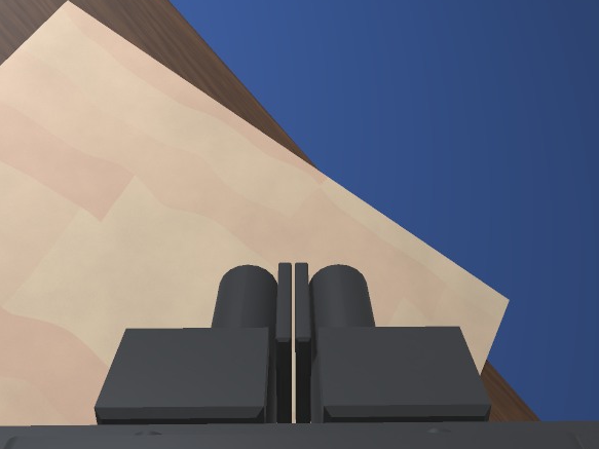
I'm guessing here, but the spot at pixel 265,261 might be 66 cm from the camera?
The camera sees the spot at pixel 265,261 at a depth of 46.3 cm.
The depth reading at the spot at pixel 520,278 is 144.5 cm.
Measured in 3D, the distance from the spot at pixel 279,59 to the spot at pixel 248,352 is 140.5 cm.
